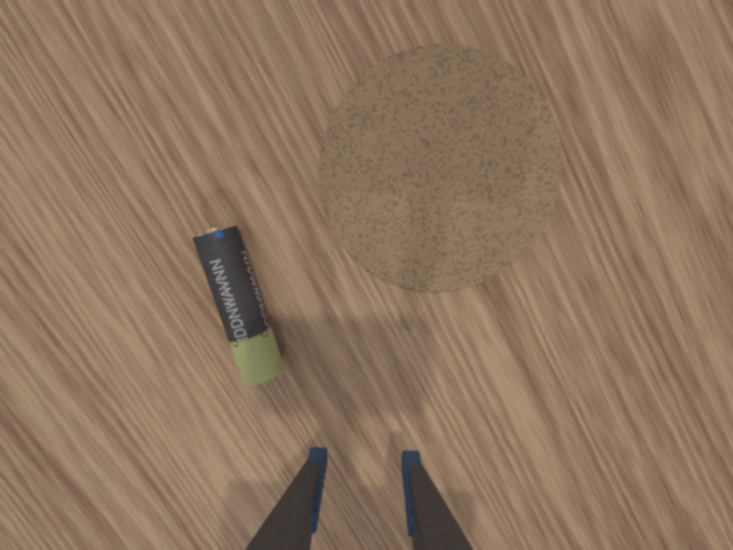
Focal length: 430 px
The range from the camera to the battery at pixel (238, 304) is 17.3 cm.
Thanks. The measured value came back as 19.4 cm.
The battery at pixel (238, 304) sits 19.4 cm from the camera.
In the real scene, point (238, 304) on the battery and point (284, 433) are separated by 8 cm, point to point.
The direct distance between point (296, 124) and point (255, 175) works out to 3 cm.
